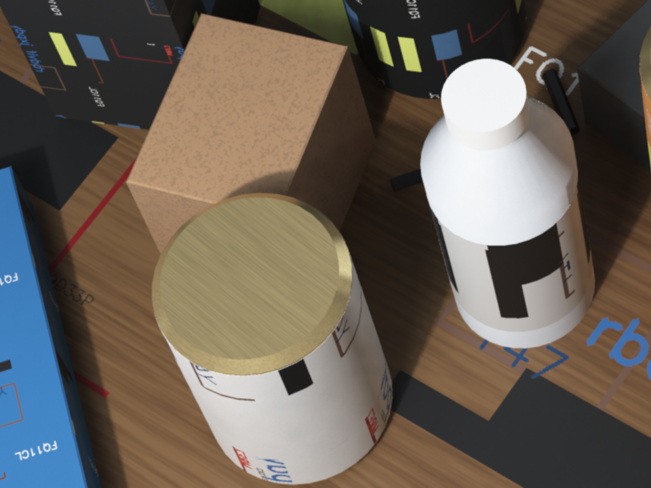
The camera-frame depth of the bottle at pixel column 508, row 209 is 90.2 centimeters.
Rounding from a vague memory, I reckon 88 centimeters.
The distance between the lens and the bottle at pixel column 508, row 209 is 90.2 centimeters.
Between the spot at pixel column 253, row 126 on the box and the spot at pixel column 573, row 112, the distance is 14.6 centimeters.
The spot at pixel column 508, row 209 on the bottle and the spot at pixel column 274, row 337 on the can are 9.6 centimeters apart.
